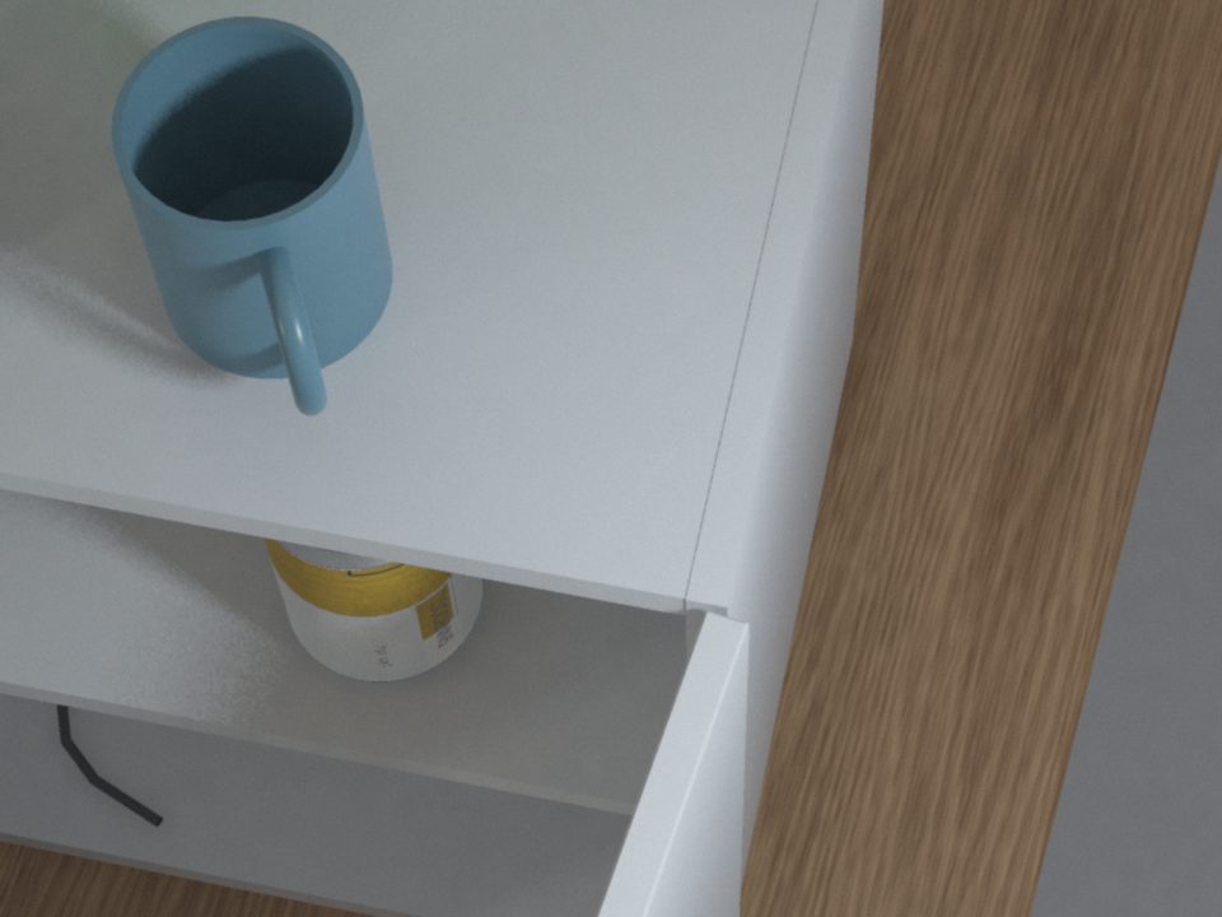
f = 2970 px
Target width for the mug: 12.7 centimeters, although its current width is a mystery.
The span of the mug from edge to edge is 7.3 centimeters.
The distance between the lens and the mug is 95.6 centimeters.
